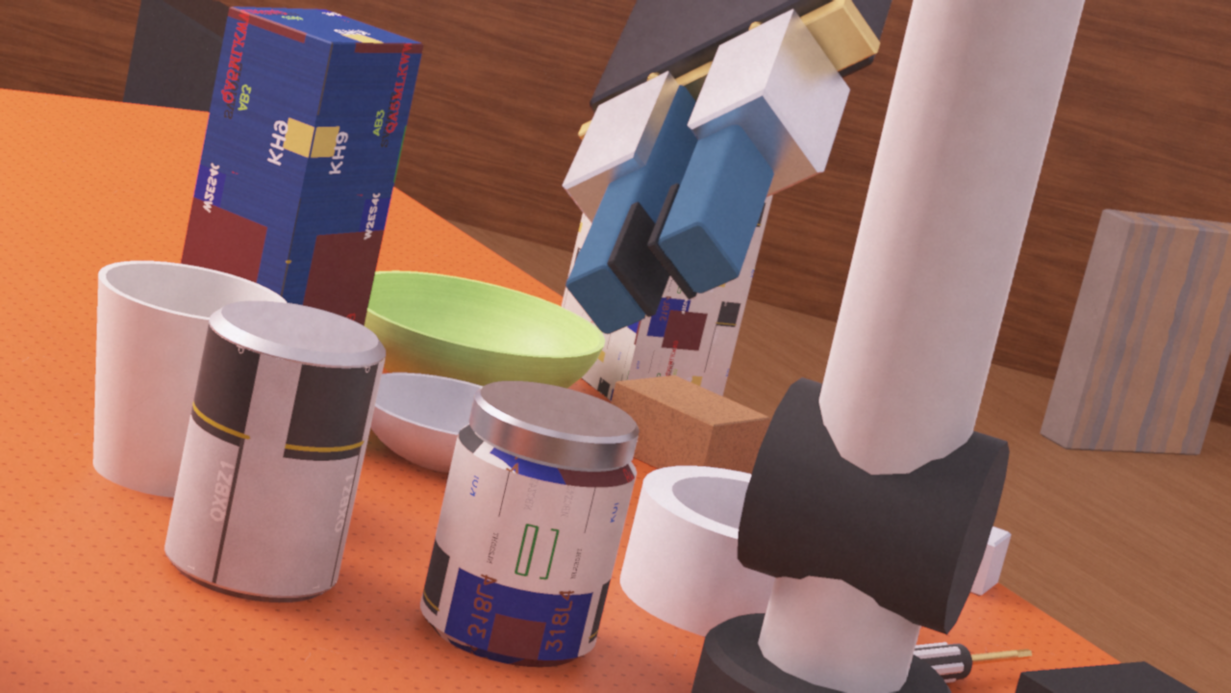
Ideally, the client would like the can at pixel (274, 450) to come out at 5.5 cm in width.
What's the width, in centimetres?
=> About 7.3 cm across.
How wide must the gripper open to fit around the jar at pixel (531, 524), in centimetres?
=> Around 7.4 cm, I'd say.
